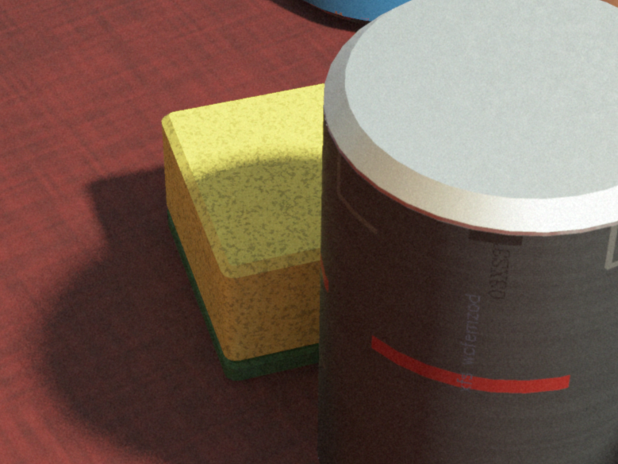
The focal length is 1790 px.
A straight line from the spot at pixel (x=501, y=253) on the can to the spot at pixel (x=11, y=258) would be 181 millimetres long.
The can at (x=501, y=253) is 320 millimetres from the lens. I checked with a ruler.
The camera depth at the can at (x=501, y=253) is 320 millimetres.
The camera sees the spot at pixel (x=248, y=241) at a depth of 415 millimetres.
